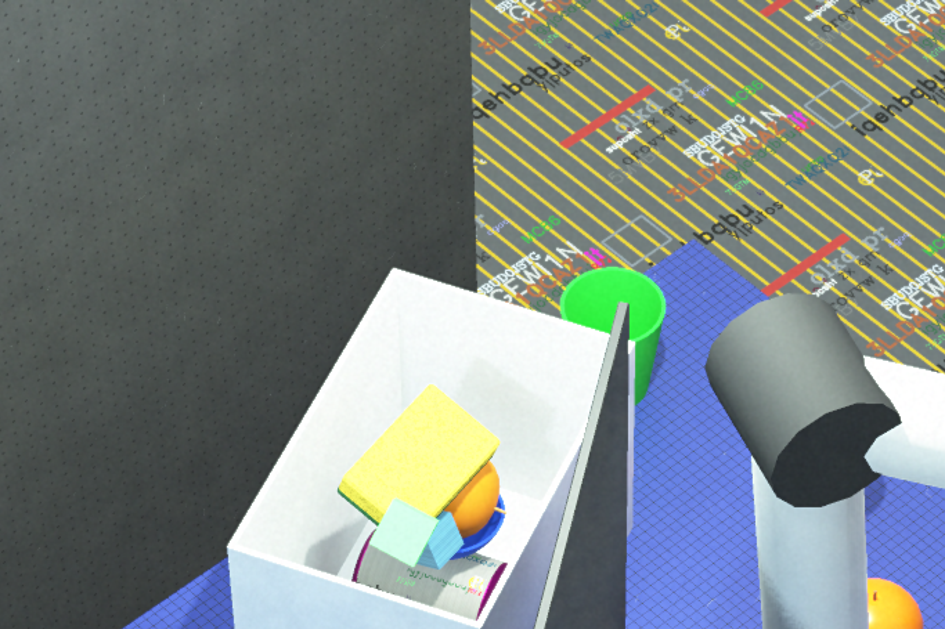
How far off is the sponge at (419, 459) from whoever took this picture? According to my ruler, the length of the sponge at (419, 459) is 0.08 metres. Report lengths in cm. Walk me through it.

True span = 8.0 cm, as given
Opposite edges: (369, 519), (467, 412)
Span in pixels = √((467 - 369)² + (519 - 412)²) = 145 px
Focal length ≈ 4730 px
Depth = focal length · true span / span in pixels = 4730 · 8.0 / 145 = 261.0 cm
